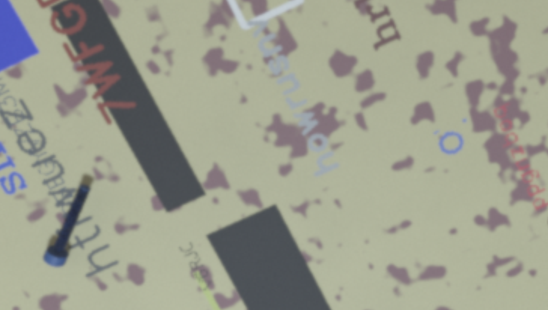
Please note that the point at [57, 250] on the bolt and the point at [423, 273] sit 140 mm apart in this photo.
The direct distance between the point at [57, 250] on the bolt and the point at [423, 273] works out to 140 mm.
